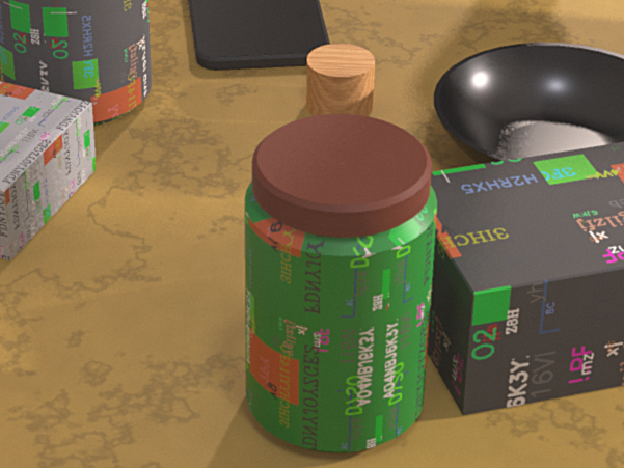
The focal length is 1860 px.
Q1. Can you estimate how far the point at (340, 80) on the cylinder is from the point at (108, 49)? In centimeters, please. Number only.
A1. 12.1

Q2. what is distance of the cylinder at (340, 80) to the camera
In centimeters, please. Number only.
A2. 97.7

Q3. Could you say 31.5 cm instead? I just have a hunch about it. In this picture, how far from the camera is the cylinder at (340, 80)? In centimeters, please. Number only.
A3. 97.7

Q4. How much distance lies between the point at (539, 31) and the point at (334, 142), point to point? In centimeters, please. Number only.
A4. 36.8

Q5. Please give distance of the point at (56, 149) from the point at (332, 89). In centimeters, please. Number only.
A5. 16

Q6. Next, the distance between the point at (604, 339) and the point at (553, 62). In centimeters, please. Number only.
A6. 24.8

